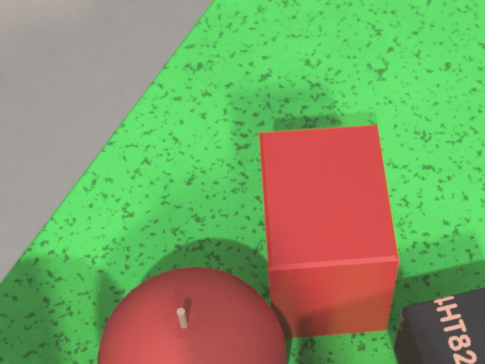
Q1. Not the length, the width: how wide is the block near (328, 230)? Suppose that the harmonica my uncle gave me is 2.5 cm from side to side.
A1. 4.4 cm.

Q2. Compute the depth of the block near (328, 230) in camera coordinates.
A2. 32.6 cm.

